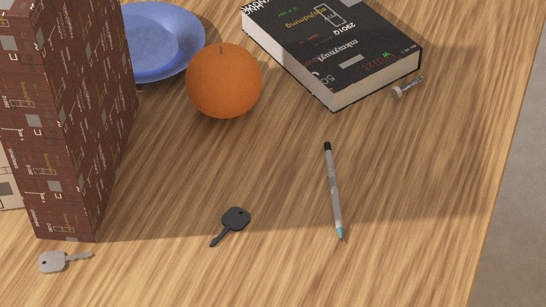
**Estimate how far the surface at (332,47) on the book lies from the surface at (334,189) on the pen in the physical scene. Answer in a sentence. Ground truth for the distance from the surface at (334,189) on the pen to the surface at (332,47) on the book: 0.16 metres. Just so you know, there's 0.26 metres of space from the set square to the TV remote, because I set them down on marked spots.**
The Euclidean distance from the surface at (334,189) on the pen to the surface at (332,47) on the book measures 0.16 metres.

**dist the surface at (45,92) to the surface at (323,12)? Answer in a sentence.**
The distance from the surface at (45,92) to the surface at (323,12) is 0.354 metres.

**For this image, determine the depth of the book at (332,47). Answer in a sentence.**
The book at (332,47) is at a depth of 0.809 metres.

